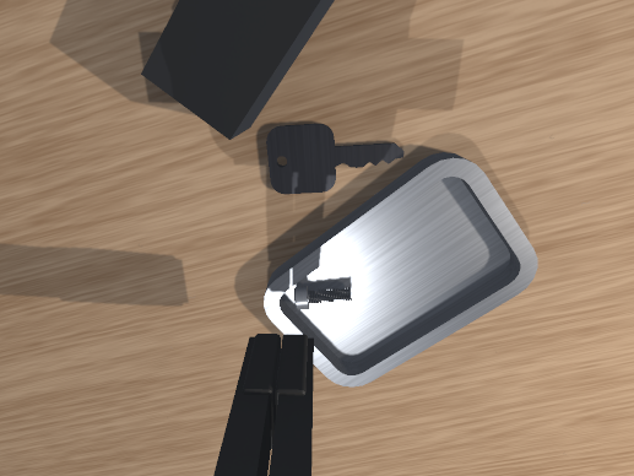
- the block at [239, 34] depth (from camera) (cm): 10.3
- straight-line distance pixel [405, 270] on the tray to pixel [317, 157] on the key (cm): 5.7
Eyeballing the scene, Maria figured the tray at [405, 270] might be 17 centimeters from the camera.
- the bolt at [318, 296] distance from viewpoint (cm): 15.6
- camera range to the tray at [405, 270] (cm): 15.9
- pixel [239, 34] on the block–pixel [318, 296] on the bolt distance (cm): 9.4
